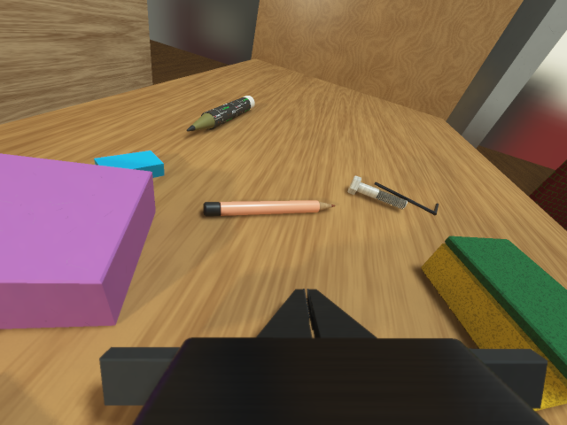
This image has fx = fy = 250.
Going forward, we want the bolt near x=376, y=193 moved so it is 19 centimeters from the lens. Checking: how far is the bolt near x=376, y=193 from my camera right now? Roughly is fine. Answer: 24 centimeters
